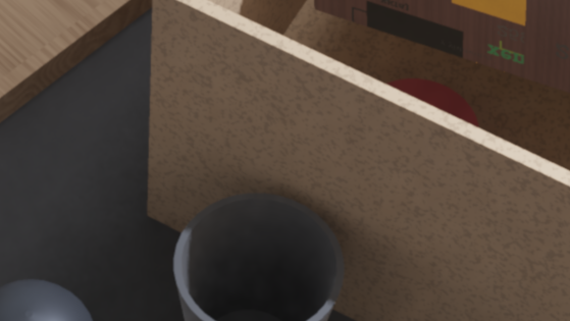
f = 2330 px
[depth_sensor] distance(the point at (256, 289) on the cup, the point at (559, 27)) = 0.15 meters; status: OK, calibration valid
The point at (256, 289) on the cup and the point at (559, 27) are 0.15 meters apart.
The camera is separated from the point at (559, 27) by 0.8 meters.
